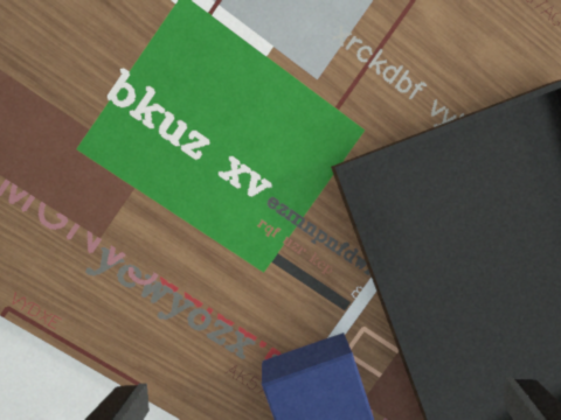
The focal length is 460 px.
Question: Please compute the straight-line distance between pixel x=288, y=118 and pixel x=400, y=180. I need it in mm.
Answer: 45

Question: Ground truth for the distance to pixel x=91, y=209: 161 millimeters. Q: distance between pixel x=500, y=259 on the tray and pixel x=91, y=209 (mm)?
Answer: 147

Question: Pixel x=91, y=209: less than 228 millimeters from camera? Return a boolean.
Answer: true

